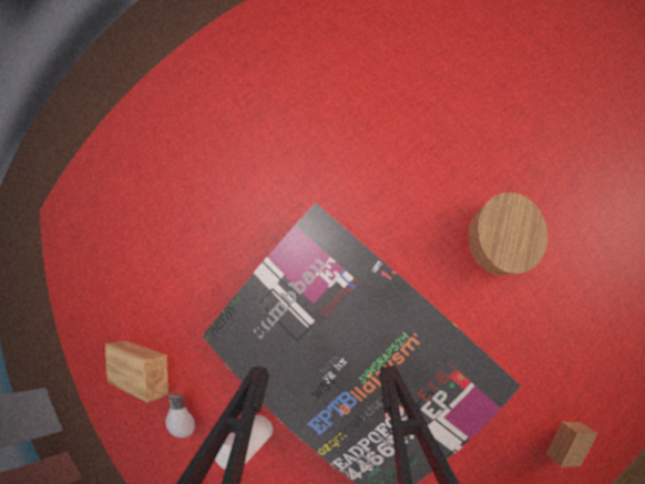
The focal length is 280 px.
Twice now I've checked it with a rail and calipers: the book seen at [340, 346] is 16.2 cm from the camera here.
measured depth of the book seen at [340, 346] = 16.2 cm
